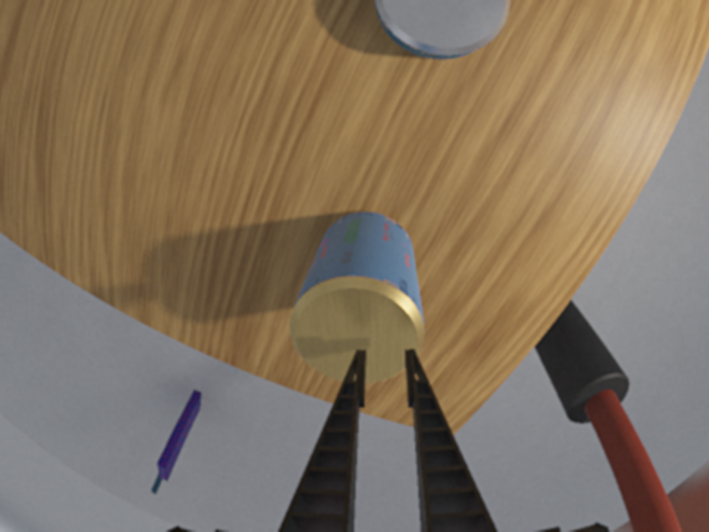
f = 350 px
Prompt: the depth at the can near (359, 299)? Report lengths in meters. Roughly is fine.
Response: 0.17 metres

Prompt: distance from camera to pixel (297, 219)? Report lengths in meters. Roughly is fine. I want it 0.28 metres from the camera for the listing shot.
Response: 0.27 metres

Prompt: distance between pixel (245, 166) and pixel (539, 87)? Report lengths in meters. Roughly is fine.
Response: 0.23 metres

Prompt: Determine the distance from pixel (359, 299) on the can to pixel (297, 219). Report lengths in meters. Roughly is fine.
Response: 0.12 metres

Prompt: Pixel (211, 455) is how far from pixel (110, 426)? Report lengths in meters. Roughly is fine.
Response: 0.91 metres

